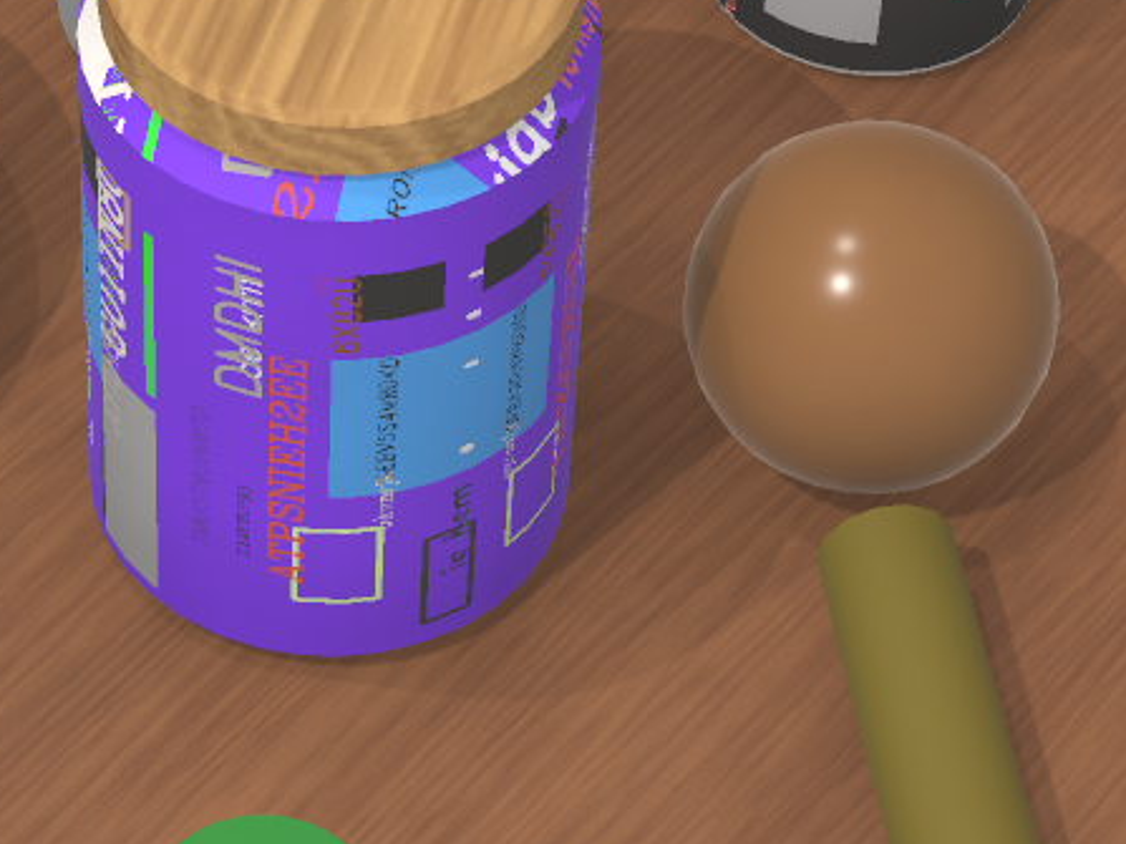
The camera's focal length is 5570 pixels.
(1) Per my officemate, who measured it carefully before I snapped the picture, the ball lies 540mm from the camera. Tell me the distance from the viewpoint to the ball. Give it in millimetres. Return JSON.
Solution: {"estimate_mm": 540}
